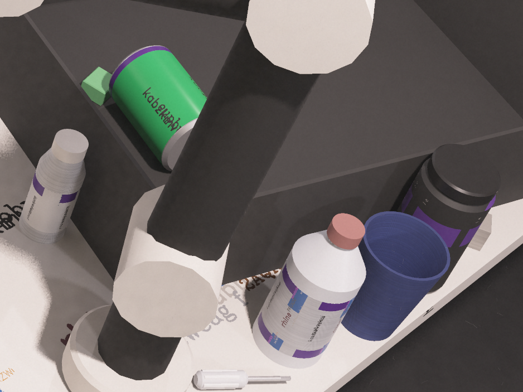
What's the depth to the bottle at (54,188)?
Roughly 1.43 m.
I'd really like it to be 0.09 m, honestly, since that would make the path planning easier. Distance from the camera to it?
About 1.43 m from the camera.
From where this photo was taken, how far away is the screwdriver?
Roughly 1.41 m.
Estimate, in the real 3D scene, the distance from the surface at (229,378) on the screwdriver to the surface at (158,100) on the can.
Straight line: 0.3 m.
